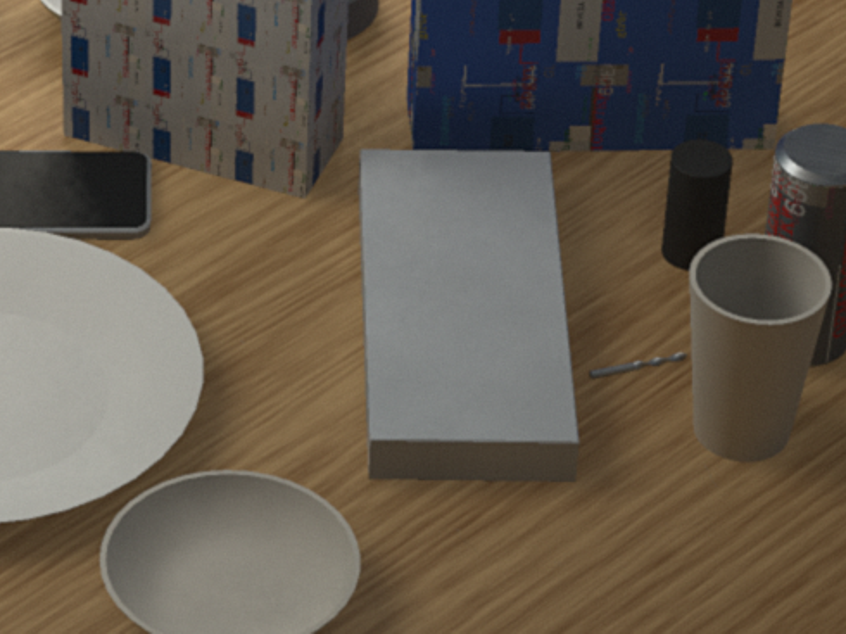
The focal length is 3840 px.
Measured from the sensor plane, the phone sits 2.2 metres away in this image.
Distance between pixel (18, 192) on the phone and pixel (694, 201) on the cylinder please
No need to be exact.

0.4 metres

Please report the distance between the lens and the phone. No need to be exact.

2.2 metres

